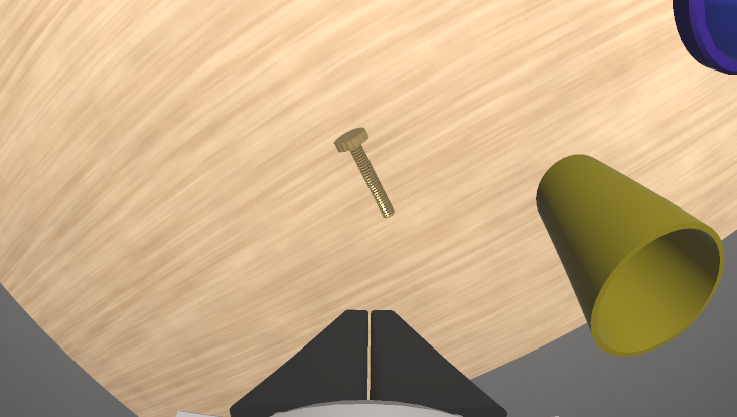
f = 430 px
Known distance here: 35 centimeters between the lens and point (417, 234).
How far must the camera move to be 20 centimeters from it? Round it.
15 centimeters.

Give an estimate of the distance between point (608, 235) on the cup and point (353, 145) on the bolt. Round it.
17 centimeters.

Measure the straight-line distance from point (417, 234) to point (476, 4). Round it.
18 centimeters.

